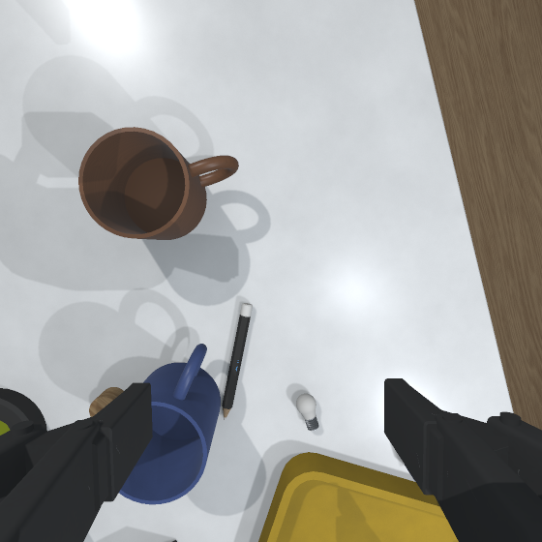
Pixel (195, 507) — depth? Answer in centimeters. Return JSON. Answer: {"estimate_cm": 34.1}
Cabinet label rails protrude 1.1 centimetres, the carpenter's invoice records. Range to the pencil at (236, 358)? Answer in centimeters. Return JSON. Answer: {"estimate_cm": 32}
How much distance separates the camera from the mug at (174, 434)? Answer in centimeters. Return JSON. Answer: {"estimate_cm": 33}
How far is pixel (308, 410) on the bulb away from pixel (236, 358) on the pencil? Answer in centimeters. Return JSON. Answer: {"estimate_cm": 8.3}
